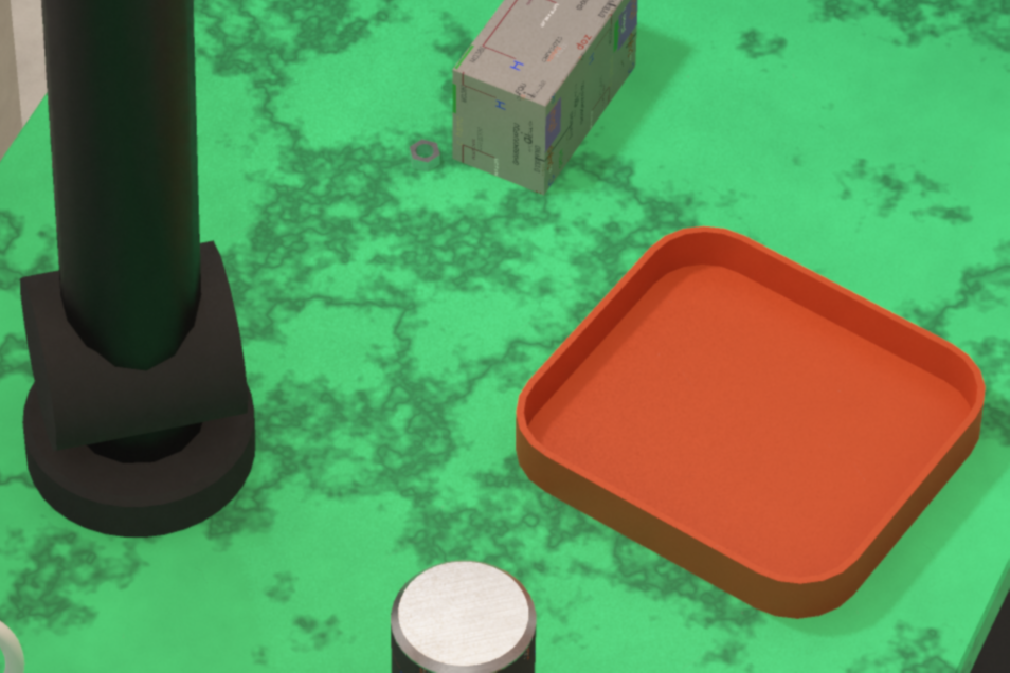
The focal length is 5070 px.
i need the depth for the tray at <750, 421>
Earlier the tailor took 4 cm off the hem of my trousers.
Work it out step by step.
Physical size ≈ 21.8 cm
Opposite edges: (580, 324), (921, 513)
Size in pixels = √((921 − 580)² + (513 − 324)²) = 390 px
Depth = focal length × physical size / size in pixels = 5070 × 21.8 / 390 = 283.4 cm
